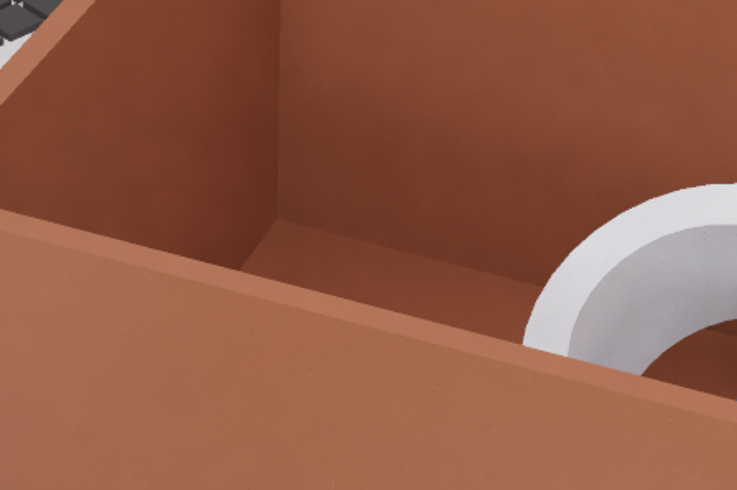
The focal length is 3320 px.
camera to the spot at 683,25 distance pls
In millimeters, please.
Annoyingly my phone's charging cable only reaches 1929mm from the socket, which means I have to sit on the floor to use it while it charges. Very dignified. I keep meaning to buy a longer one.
1057mm.
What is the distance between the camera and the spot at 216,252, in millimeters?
1112mm.
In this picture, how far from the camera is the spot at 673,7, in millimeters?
1055mm.
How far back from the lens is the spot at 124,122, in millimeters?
1005mm.
